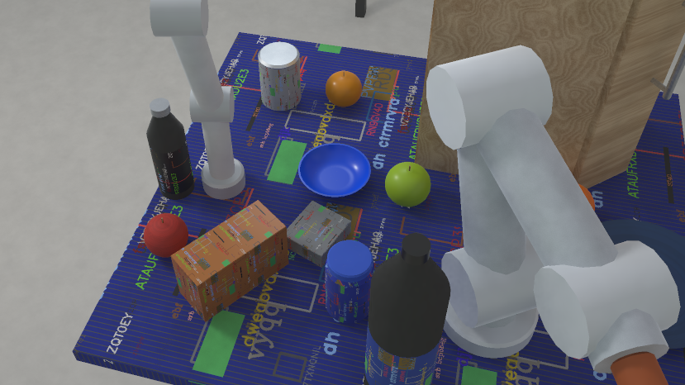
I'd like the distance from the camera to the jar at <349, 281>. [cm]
98.2
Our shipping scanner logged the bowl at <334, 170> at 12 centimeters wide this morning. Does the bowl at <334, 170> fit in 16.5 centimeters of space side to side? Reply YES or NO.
YES
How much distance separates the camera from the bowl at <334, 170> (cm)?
126.2
